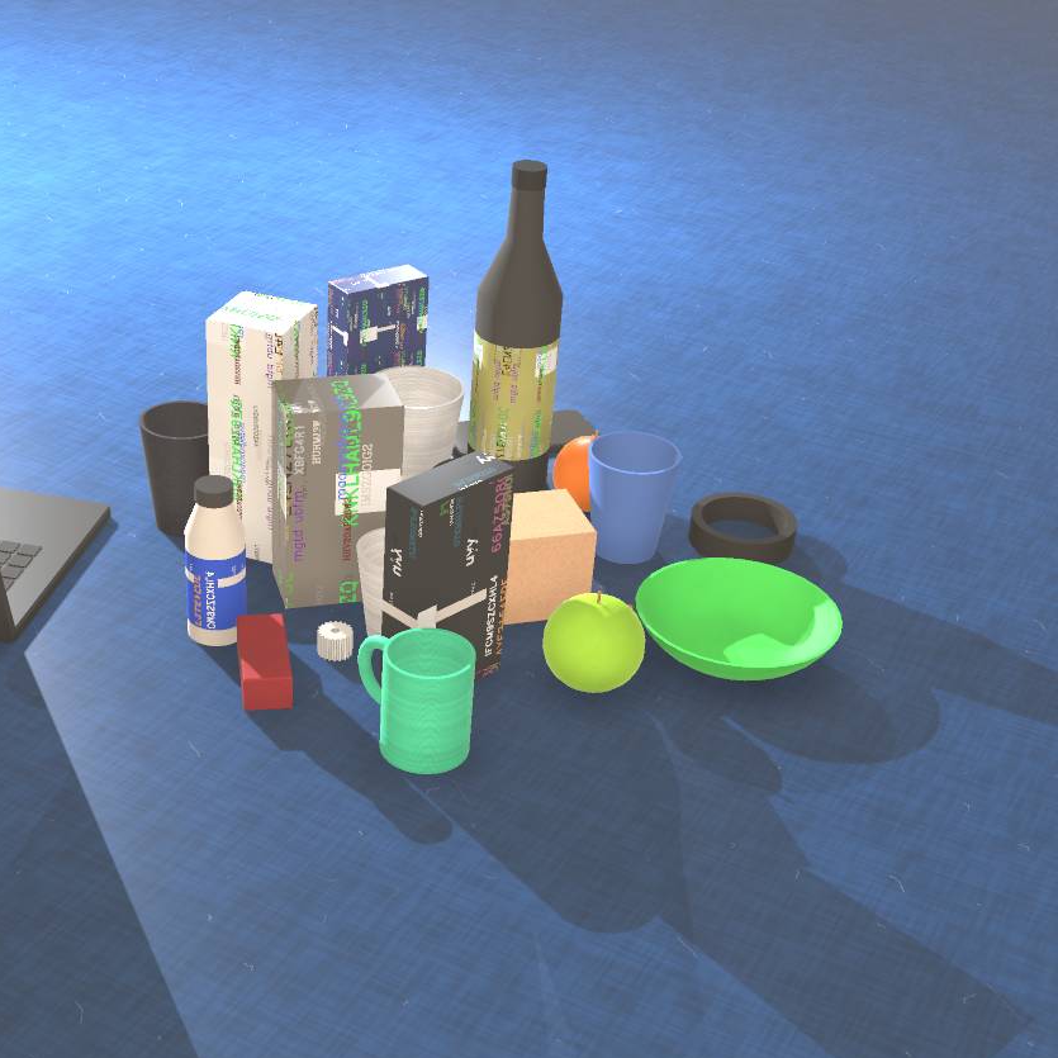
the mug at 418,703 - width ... 0.07 m
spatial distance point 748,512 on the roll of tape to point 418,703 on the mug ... 0.5 m
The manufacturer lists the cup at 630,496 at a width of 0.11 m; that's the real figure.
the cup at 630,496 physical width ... 0.11 m
